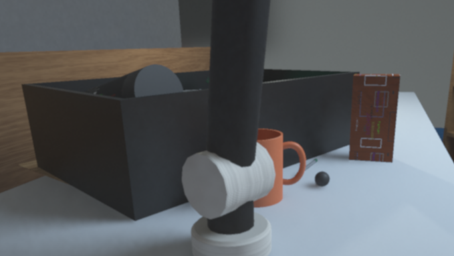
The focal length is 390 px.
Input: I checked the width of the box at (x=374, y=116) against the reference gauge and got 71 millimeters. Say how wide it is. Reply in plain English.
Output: 71 millimeters wide.
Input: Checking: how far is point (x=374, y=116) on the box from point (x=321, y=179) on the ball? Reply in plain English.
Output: 176 millimeters
